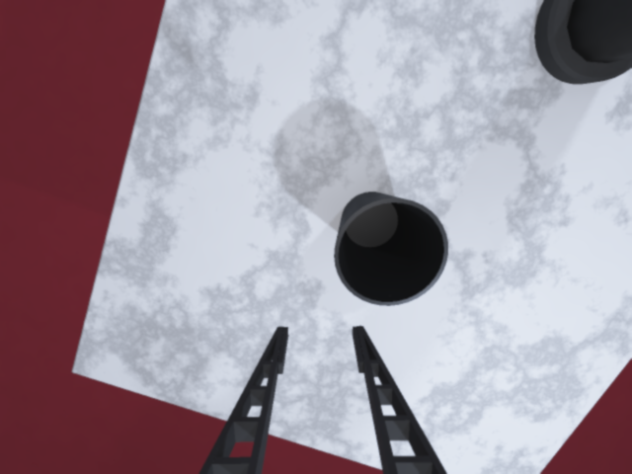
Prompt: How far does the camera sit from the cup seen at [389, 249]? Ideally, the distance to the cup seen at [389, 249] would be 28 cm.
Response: 32.5 cm

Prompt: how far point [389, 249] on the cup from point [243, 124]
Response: 17.1 cm

